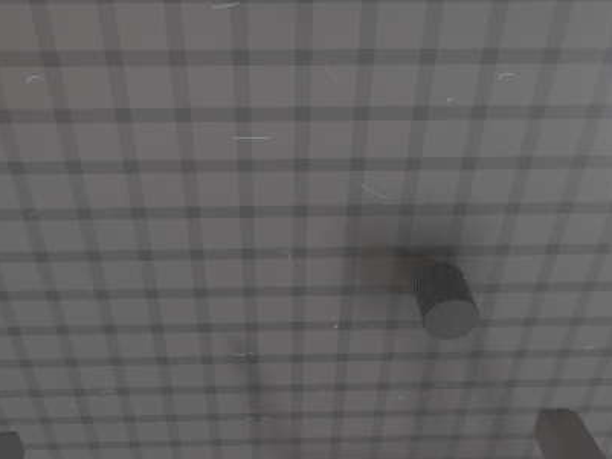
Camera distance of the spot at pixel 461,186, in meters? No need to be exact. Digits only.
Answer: 0.26
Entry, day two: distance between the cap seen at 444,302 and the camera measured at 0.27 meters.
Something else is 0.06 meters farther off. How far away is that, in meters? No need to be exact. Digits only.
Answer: 0.33
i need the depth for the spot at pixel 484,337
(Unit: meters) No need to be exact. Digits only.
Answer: 0.32
